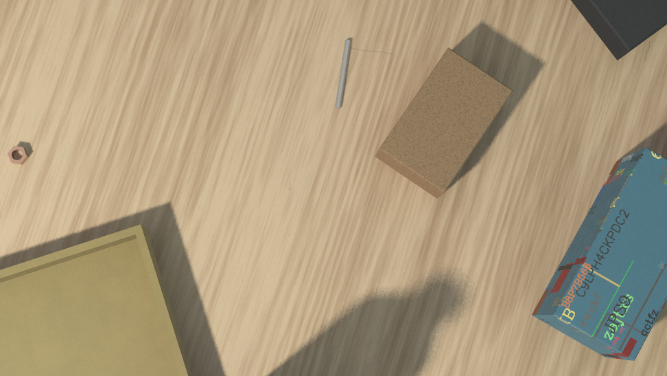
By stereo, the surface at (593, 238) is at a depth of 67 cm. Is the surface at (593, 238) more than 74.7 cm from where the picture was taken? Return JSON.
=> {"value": false}
